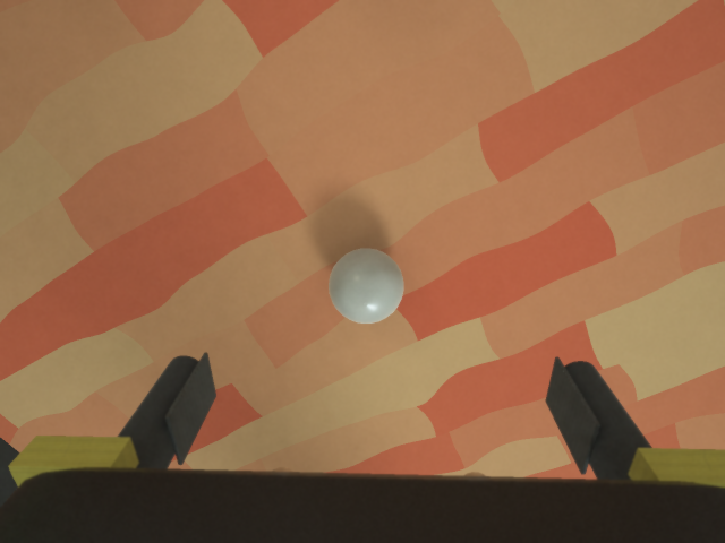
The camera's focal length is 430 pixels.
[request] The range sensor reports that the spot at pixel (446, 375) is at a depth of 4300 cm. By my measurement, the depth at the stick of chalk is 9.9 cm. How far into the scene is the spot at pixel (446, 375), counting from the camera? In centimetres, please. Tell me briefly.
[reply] I think there's been a mix-up: it looks like 27.5 cm, not 4300 cm.
